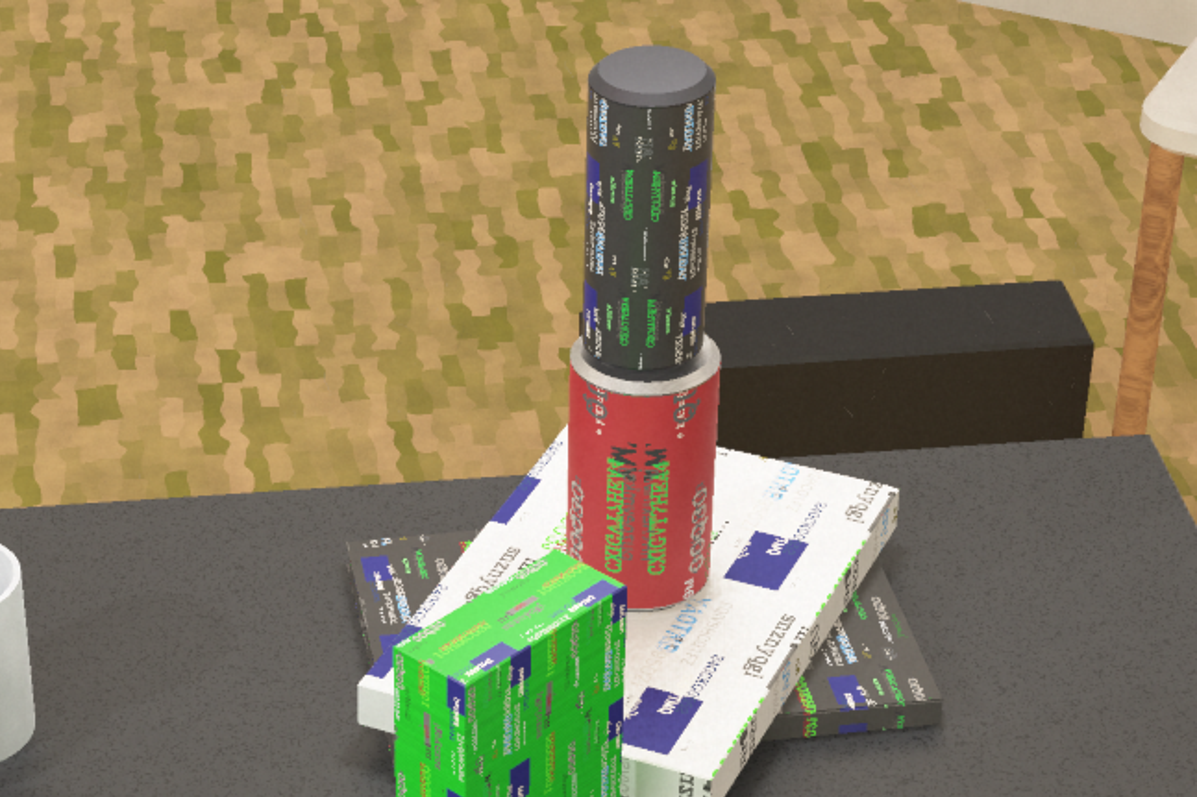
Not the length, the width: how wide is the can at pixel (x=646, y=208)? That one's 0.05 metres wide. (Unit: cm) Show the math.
True size = 5.0 cm (given)
So the width is 5.0 cm.
